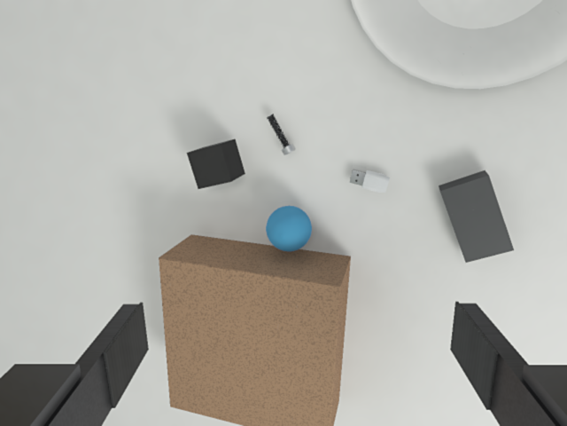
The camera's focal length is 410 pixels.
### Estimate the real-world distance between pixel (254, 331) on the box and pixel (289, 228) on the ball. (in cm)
about 10.1 centimetres

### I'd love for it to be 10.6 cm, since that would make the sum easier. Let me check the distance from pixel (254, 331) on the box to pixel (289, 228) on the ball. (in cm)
about 10.1 centimetres

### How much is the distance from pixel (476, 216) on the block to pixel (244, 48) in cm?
about 24.6 centimetres

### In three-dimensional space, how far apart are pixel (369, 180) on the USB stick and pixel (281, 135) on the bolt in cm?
about 8.9 centimetres

